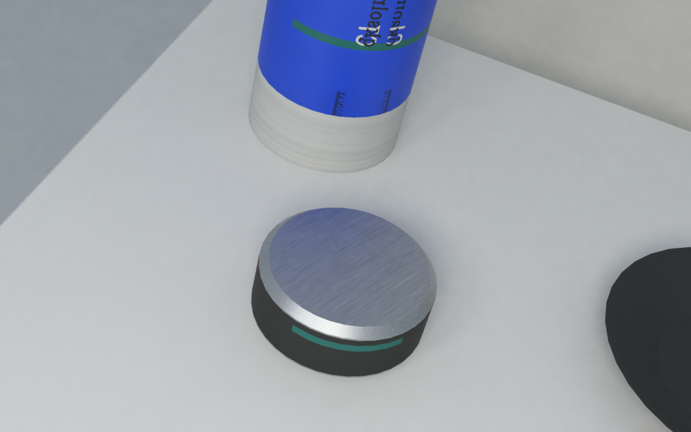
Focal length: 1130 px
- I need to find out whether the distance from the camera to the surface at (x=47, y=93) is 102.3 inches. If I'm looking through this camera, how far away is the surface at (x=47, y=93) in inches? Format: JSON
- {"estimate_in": 70.3}
